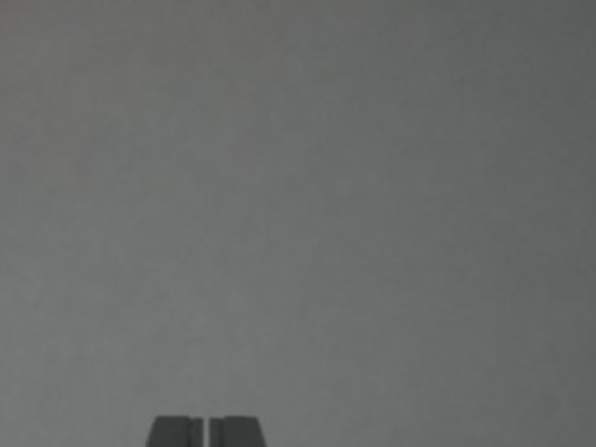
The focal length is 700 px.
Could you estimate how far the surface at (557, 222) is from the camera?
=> about 25.8 cm
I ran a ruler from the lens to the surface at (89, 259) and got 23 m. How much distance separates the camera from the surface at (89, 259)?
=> It looks closer to 23.3 cm, so I'd double-check that 23 m.
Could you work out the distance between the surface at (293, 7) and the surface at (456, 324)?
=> about 13.7 cm
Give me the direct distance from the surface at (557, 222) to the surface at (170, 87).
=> about 14.8 cm
